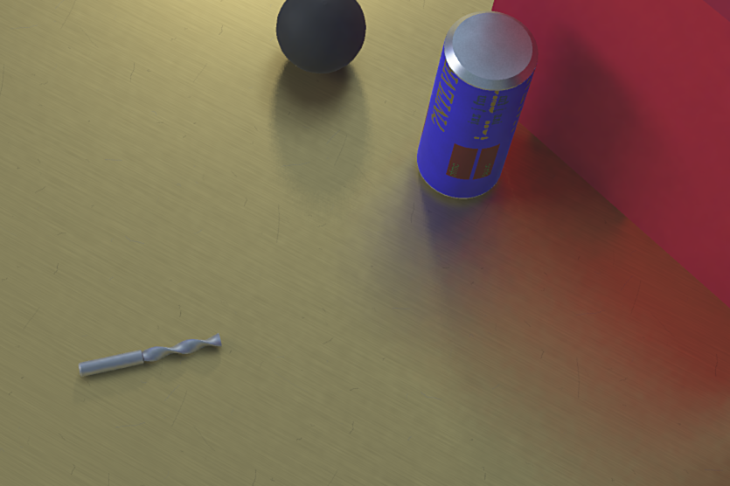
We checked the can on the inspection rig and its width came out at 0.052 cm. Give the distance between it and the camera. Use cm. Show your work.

0.052 cm can't be right, so I'll go by the picture.
Real span ≈ 5.2 cm
Edges: (432, 91), (518, 118)
Span in the image = √((518 − 432)² + (118 − 91)²) = 90 px
Focal length ≈ 1880 px
Distance = focal length × real span ÷ span in the image = 1880 × 5.2 ÷ 90 = 108.6 cm
